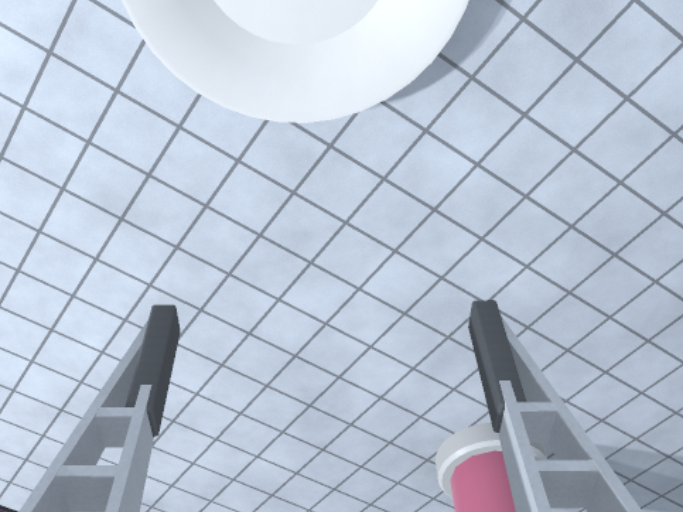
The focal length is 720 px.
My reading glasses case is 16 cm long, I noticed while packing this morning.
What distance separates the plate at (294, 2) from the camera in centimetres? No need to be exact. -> 37 cm.
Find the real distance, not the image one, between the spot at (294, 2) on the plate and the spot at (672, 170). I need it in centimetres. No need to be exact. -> 24 cm or so.
